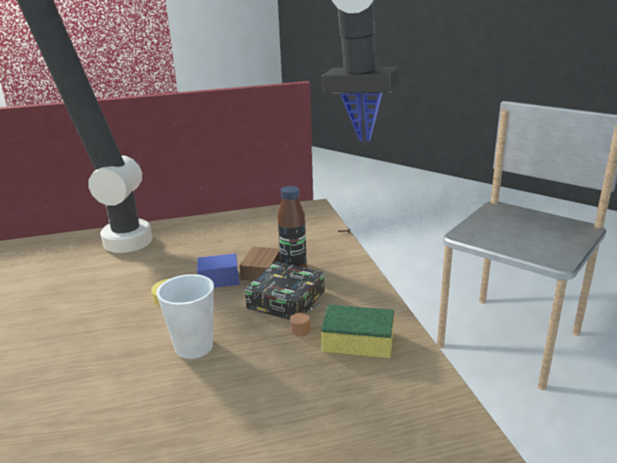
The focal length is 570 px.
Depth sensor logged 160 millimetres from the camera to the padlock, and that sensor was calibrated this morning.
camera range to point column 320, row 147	4406 millimetres
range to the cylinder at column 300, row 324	818 millimetres
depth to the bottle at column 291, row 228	953 millimetres
